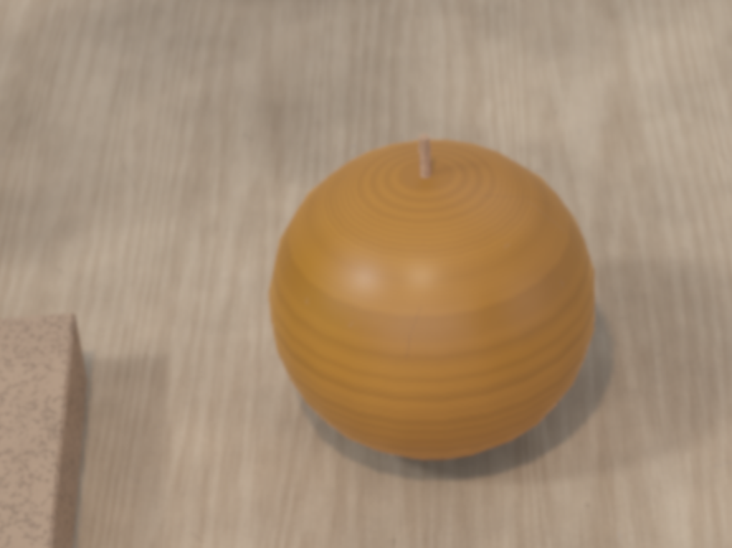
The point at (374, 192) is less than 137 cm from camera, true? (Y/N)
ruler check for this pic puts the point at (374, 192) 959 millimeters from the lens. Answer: Y.
